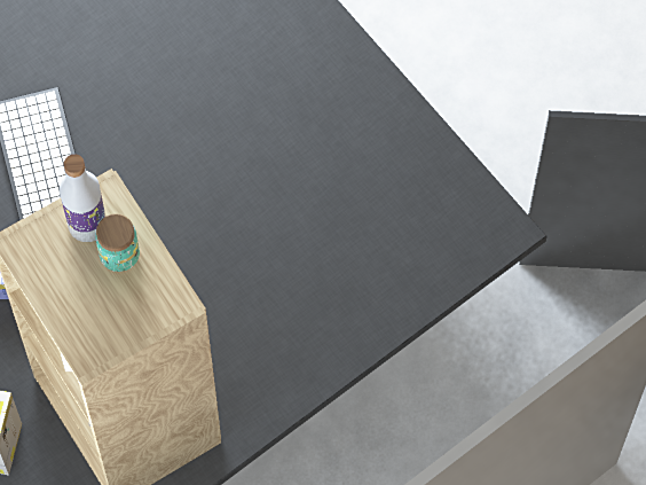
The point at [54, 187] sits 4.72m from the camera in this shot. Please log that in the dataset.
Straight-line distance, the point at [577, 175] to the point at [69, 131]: 1.01m.
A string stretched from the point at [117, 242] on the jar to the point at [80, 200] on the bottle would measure 0.09m.
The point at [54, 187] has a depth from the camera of 4.72m.
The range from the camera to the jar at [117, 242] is 3.86m.
